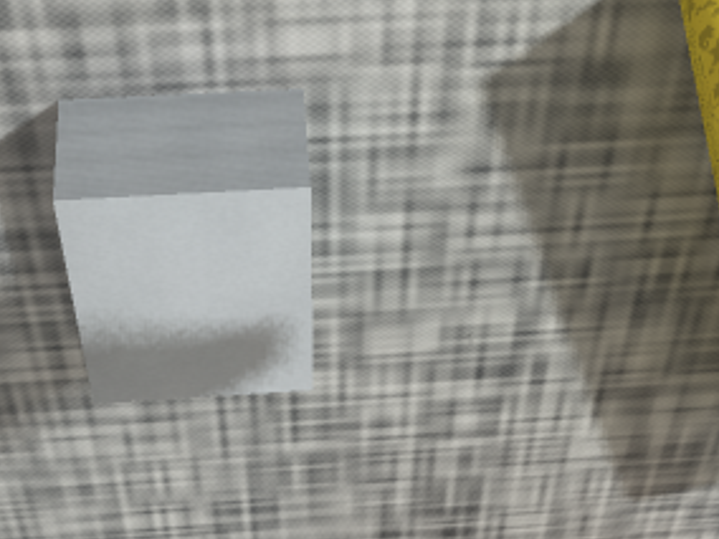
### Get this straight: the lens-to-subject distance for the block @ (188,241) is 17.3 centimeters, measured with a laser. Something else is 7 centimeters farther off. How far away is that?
24.3 centimeters

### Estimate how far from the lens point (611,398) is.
About 23.3 centimeters

